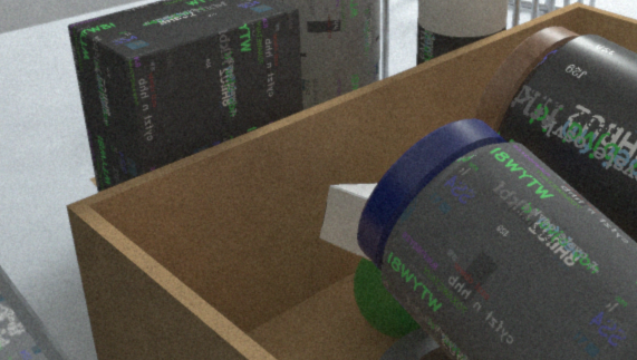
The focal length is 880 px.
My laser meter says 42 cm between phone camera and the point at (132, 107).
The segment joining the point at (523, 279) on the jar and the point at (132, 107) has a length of 21.9 cm.
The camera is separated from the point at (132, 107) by 42 cm.
